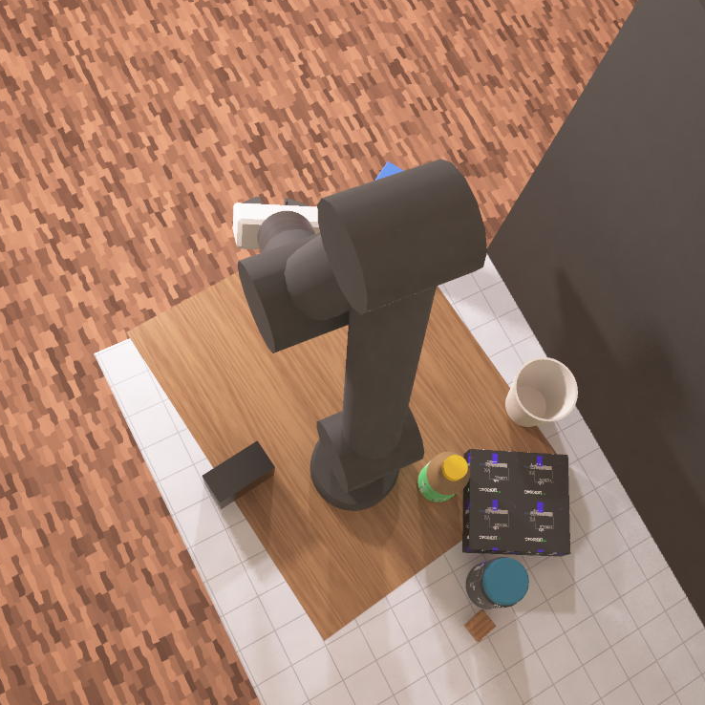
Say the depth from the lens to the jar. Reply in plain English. The camera is 109.1 cm from the jar.
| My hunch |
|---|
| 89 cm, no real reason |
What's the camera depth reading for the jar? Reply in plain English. Its depth is about 109.1 cm.
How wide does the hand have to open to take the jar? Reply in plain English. Close to 5.8 cm.
